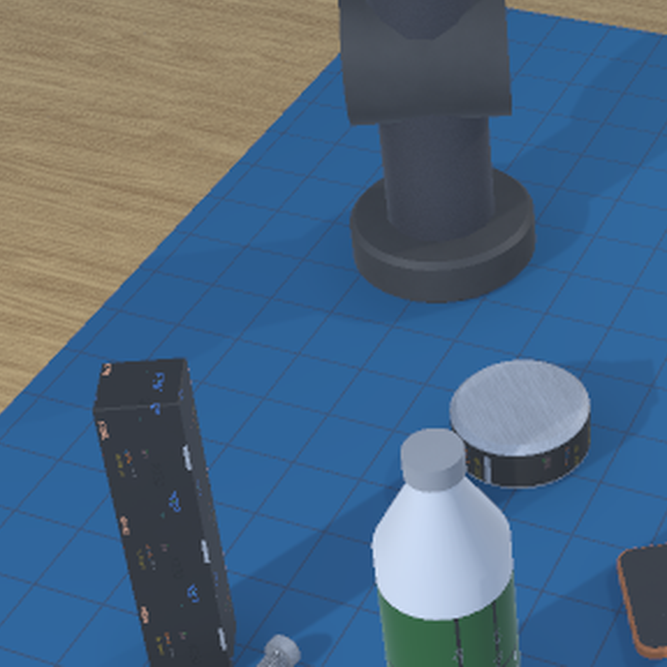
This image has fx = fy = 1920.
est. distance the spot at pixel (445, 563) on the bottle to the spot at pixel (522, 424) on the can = 0.245 metres.
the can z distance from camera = 1.144 metres.
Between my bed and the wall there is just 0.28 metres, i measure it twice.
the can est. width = 0.082 metres.
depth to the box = 0.966 metres.
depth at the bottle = 0.902 metres.
